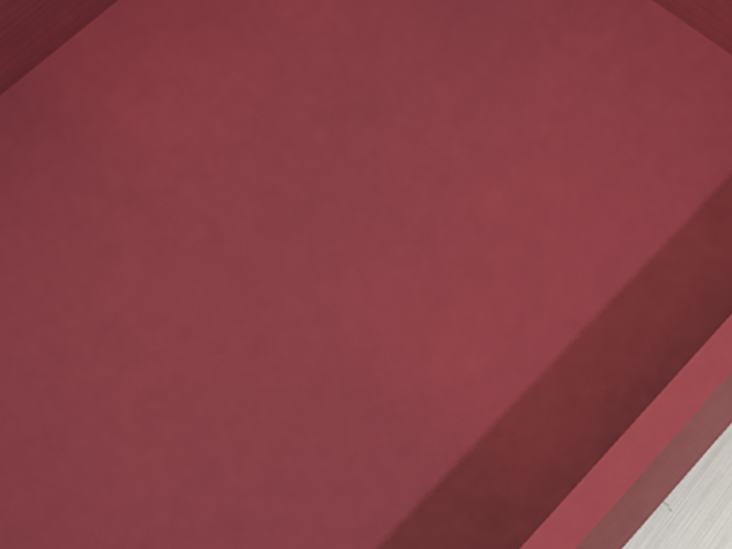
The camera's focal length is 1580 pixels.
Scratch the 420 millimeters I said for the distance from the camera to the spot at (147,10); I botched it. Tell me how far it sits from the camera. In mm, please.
about 373 millimeters
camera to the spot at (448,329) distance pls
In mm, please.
about 336 millimeters
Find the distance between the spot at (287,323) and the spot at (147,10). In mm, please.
about 89 millimeters
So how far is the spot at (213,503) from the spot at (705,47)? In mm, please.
about 158 millimeters
